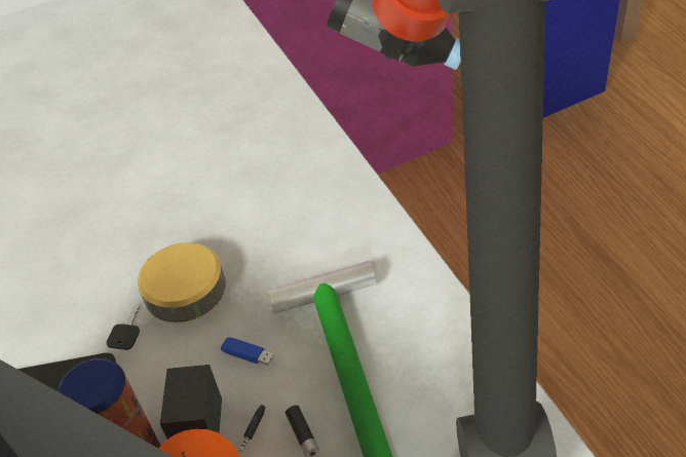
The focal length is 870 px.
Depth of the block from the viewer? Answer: ~0.775 m
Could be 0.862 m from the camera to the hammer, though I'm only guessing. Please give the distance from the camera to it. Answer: ~0.806 m
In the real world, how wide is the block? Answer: ~0.053 m
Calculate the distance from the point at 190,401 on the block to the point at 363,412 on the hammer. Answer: ~0.154 m
